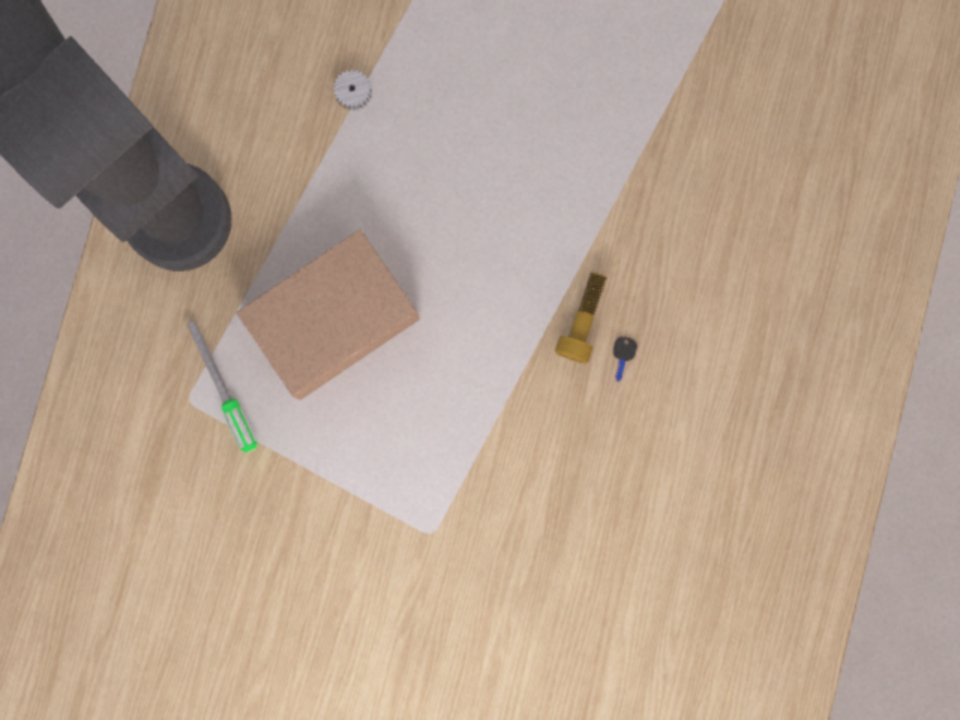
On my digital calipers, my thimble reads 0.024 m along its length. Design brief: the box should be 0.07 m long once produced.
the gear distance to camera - 1.17 m
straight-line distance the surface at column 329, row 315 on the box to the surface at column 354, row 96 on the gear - 0.2 m
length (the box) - 0.12 m
